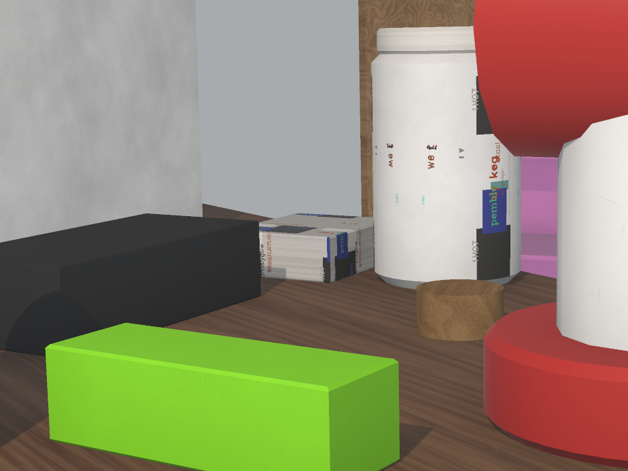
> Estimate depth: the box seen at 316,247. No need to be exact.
81 centimetres
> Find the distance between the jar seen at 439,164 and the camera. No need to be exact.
76 centimetres
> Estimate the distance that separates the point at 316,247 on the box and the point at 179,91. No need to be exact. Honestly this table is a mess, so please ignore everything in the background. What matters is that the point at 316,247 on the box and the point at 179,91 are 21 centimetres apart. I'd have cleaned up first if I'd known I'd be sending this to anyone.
21 centimetres
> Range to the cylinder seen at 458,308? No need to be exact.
65 centimetres
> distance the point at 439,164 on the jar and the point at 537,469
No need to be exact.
32 centimetres
